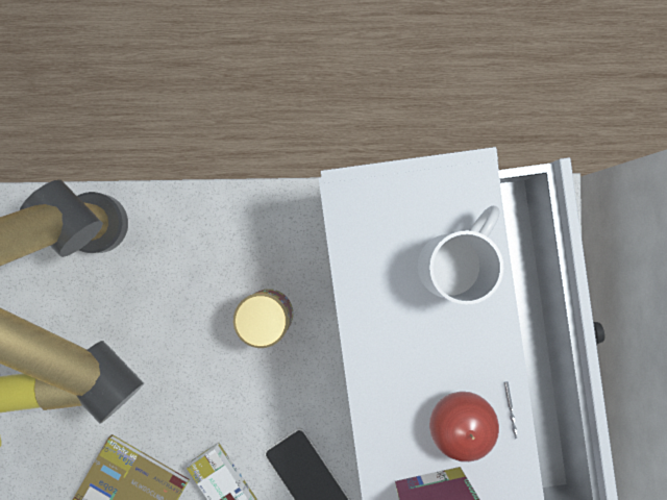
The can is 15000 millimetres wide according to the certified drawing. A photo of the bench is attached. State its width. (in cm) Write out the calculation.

15000 millimetres can't be right, so I'll go by the picture.
Distance from the camera ≈ 83.4 cm
Edges: (233, 318), (292, 318)
Size in pixels = 292 − 233 = 59 px
Focal length ≈ 630 px
True size = distance from the camera × size in pixels ÷ focal length = 83.4 × 59 ÷ 630 = 7.8 cm
